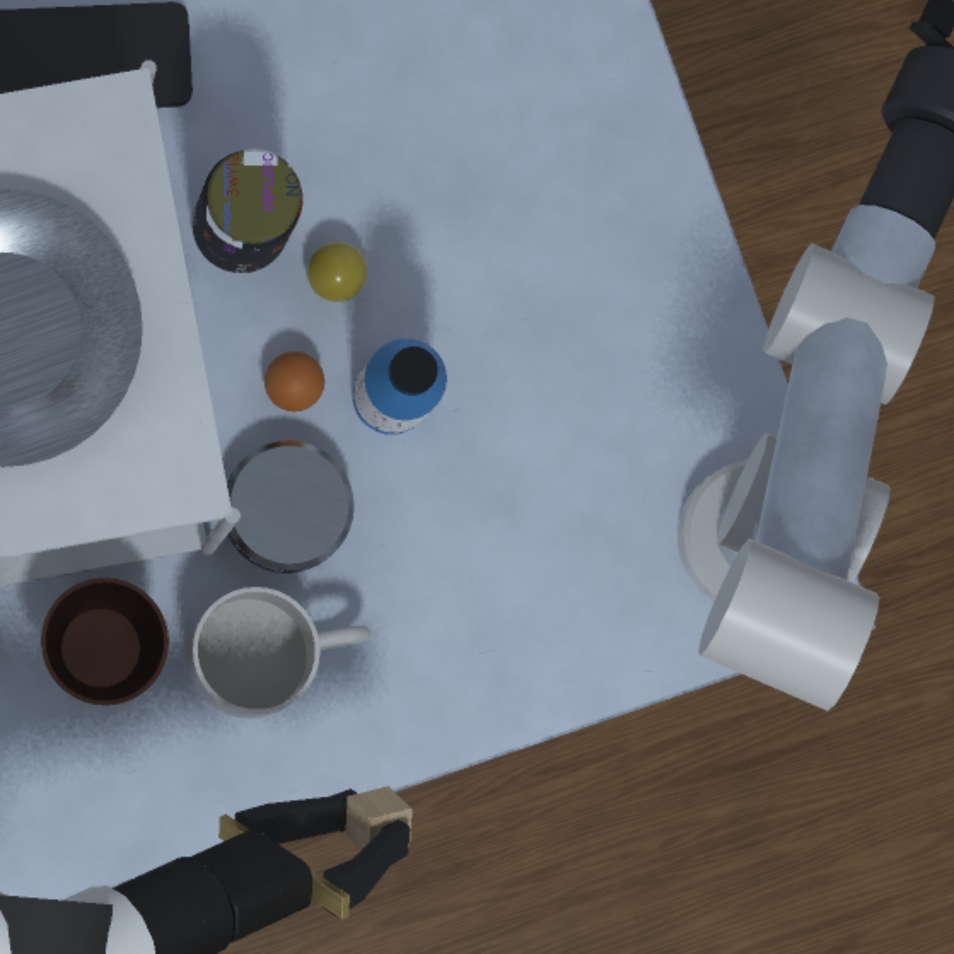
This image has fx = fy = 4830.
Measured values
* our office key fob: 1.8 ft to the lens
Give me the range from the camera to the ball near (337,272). approx. 10.4 ft
